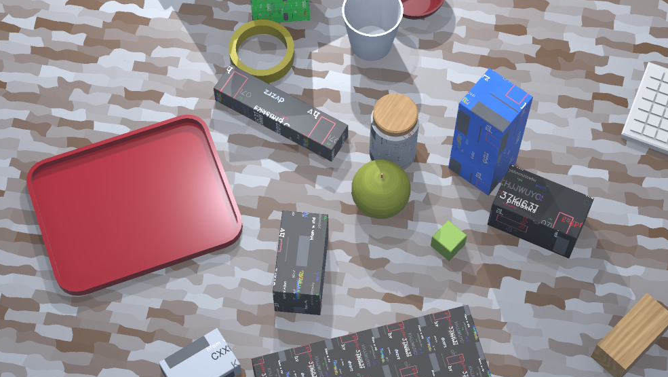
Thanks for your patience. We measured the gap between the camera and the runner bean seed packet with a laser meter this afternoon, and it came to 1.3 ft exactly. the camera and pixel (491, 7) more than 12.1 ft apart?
no

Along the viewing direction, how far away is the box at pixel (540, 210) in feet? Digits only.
6.3

